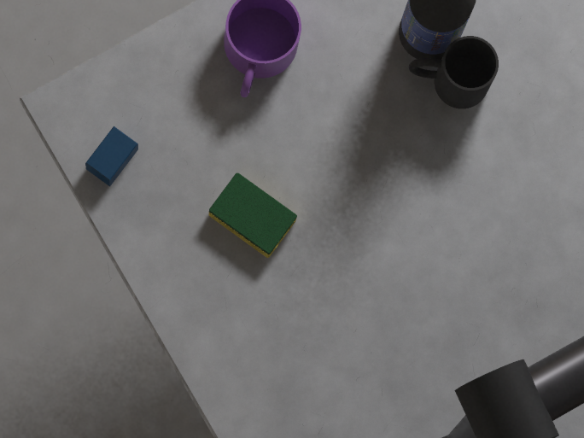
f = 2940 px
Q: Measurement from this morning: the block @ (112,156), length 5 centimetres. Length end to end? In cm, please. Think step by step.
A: Real span = 5.0 cm (your figure)
No estimate is needed, so the answer is 5.0 cm.
